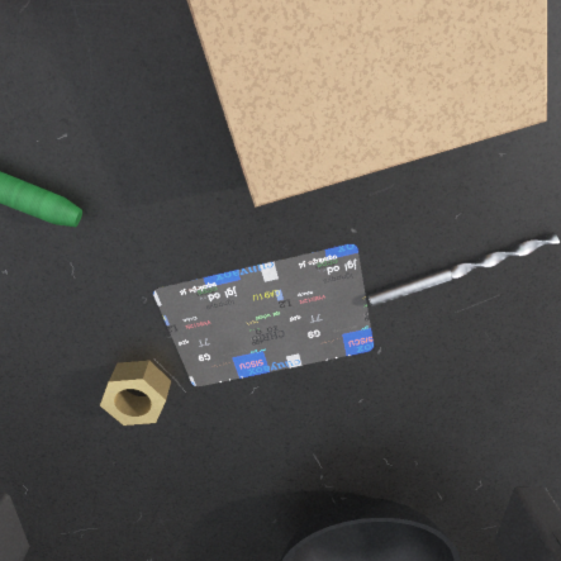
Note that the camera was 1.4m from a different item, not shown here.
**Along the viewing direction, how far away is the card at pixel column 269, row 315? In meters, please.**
0.197m

